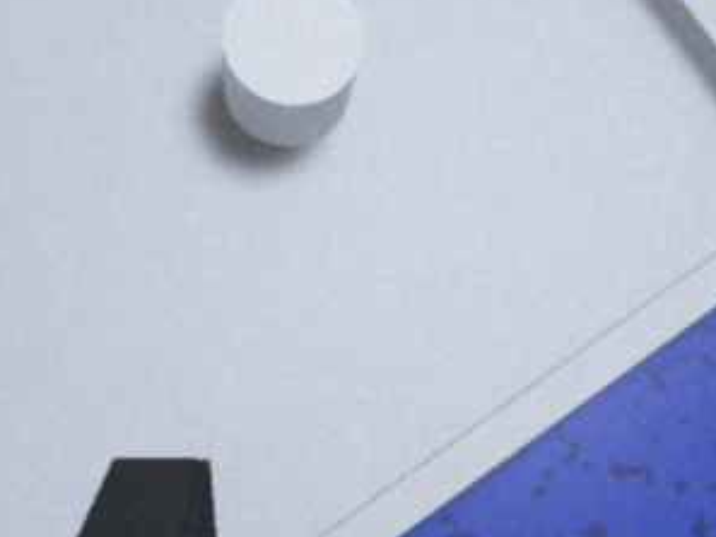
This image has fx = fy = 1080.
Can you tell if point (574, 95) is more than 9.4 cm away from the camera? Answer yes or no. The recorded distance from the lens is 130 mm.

Yes

